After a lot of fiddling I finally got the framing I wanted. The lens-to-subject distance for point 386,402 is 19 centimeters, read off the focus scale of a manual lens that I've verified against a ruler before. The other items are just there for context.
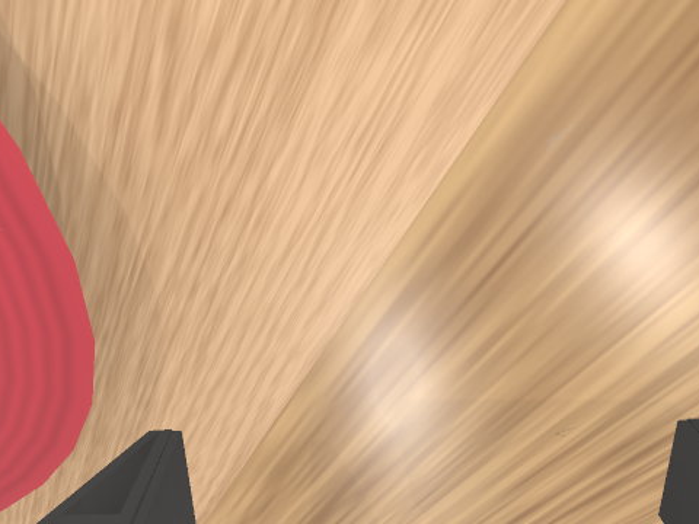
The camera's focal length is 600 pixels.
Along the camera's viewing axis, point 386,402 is 19 centimeters out.
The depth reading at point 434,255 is 14.6 centimeters.
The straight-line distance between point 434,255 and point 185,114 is 6.6 centimeters.
